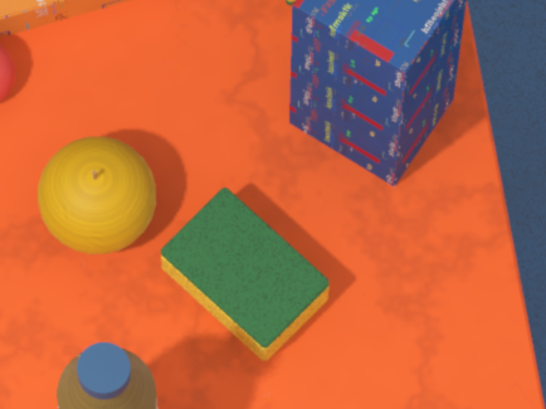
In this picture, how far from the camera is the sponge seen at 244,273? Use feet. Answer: 8.6 ft
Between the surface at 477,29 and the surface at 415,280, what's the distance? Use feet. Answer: 3.2 ft
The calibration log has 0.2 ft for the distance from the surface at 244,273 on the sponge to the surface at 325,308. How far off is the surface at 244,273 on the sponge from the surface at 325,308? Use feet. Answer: 0.2 ft
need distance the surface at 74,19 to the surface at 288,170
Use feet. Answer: 0.5 ft
